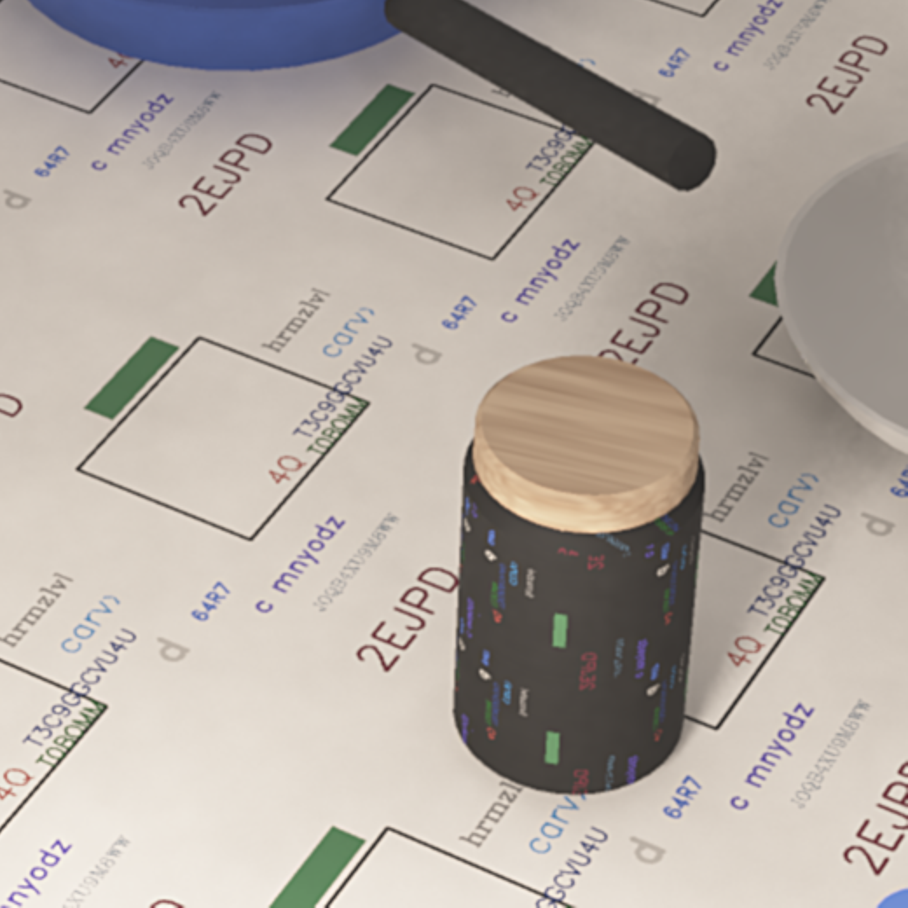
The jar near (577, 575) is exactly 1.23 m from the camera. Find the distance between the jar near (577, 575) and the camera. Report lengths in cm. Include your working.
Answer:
Depth ~ 123.0 cm (as stated)
No estimate is needed, so the answer is 123.0 cm.
